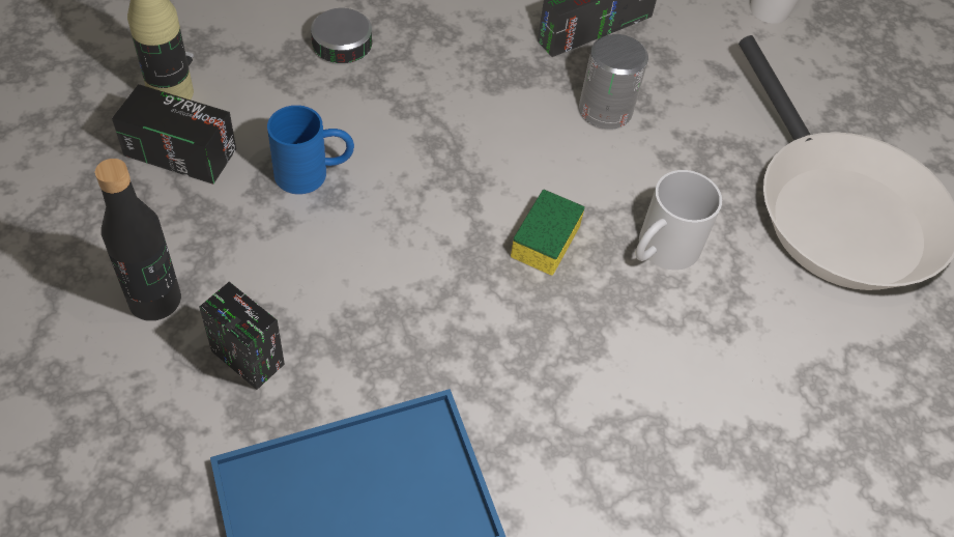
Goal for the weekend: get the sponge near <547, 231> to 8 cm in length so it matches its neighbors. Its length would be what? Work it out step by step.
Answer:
Depth ≈ 120.6 cm
Opposite edges: (529, 264), (565, 198)
Size in pixels = sqrt((565 - 529)^2 + (264 - 198)^2) = 75 px
Focal length ≈ 1000 px
Actual size = depth * size in pixels / focal length = 120.6 * 75 / 1000 = 9.0 cm
